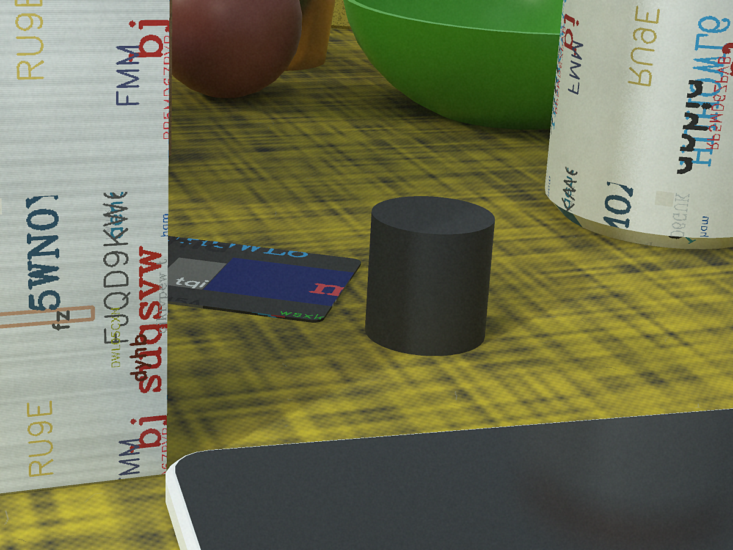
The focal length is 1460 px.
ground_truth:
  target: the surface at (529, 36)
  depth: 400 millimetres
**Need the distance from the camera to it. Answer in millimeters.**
400 millimetres

